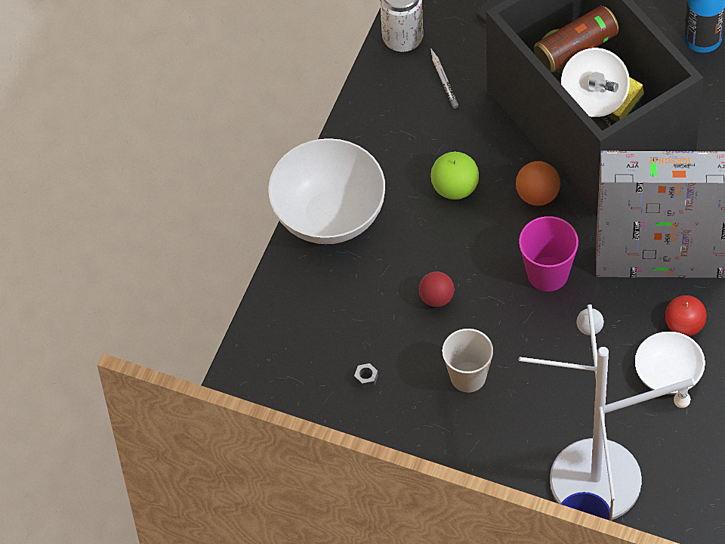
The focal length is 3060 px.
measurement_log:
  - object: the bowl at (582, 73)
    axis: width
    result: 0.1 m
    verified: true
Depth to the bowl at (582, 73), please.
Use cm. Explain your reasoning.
True size = 10.0 cm (from the question)
Endpoints: (575, 100), (621, 59)
Size in pixels = √((621 − 575)² + (100 − 59)²) = 62 px
Distance from the camera = focal length × true size / size in pixels = 3060 × 10.0 / 62 = 493.5 cm
